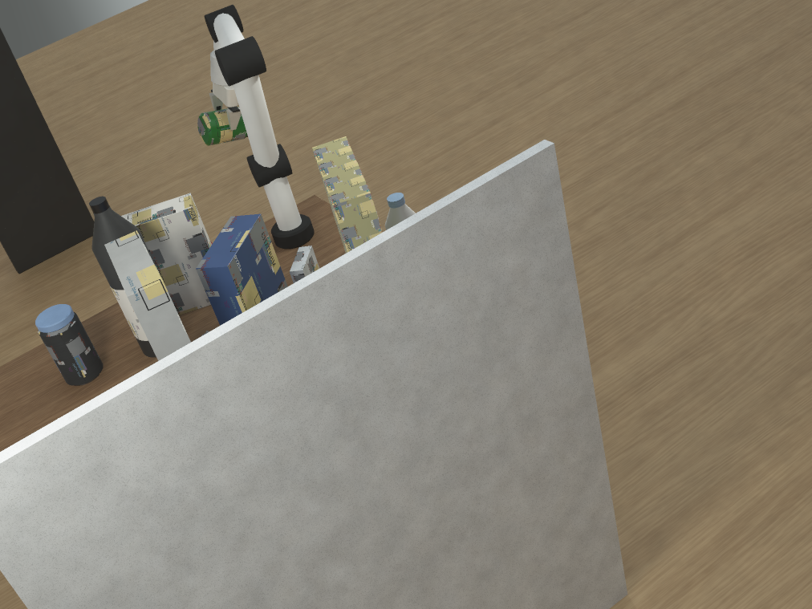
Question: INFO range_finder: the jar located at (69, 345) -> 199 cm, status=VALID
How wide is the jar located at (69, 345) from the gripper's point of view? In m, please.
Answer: 0.08 meters.

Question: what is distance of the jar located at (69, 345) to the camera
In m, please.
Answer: 1.99 meters.

